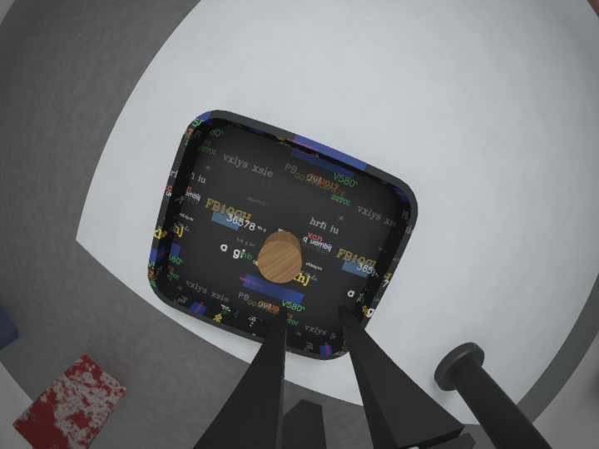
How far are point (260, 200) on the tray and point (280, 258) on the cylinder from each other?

6.7 cm

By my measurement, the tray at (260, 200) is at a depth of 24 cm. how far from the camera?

24 cm

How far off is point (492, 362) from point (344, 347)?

33.2 cm

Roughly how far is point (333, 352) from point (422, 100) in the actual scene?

29.6 cm

